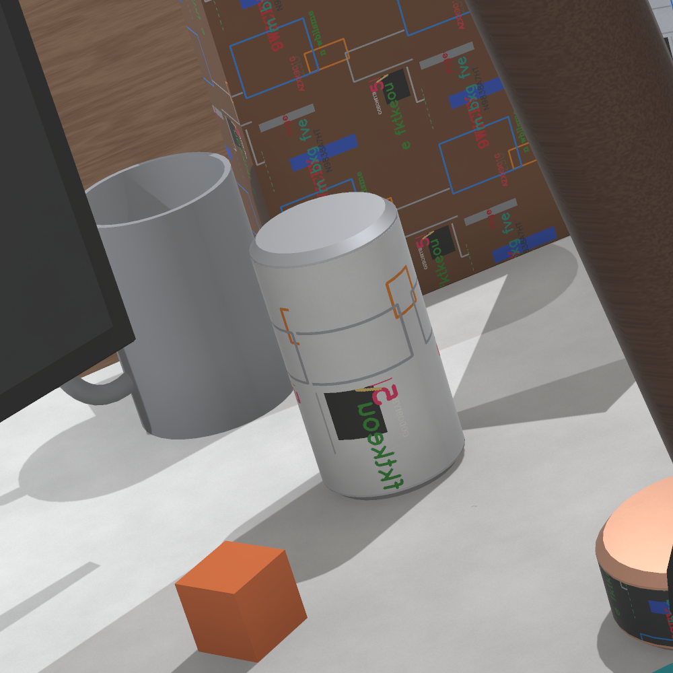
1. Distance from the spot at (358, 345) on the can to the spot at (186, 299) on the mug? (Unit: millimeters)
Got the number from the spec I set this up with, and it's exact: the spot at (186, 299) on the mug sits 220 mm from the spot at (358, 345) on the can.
Straight line: 220 millimeters.
